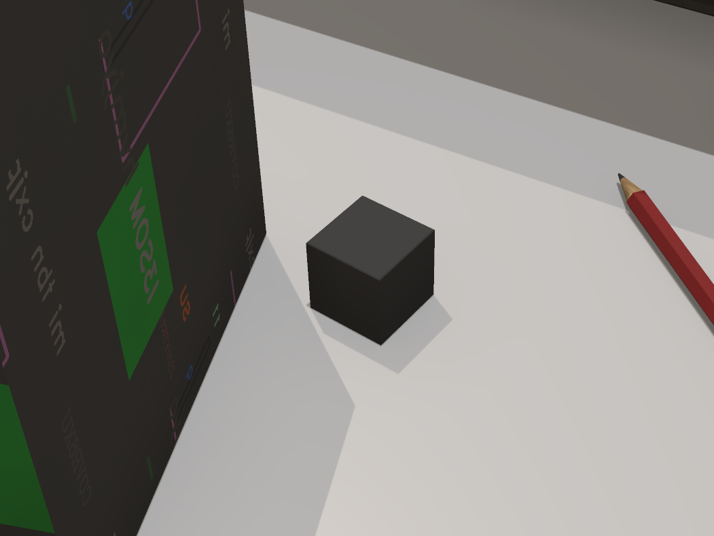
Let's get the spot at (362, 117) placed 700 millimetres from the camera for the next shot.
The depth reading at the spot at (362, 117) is 544 millimetres.
